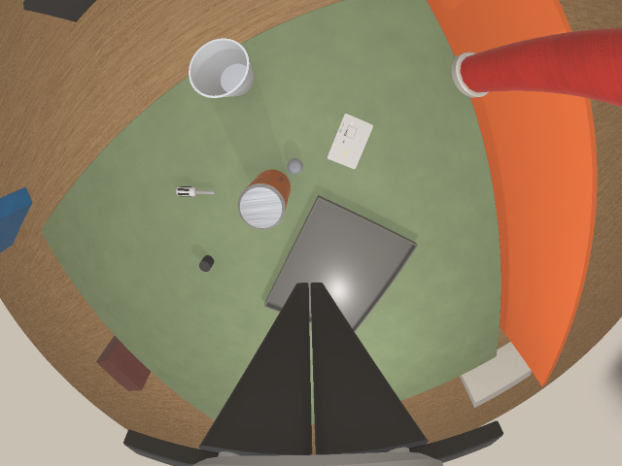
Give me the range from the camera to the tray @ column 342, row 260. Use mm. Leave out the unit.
507
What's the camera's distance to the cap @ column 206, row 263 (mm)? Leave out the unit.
481
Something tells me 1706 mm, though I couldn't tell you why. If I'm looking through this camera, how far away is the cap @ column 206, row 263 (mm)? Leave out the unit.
481
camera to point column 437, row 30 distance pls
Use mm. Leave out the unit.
326
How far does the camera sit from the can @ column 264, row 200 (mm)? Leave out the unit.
333
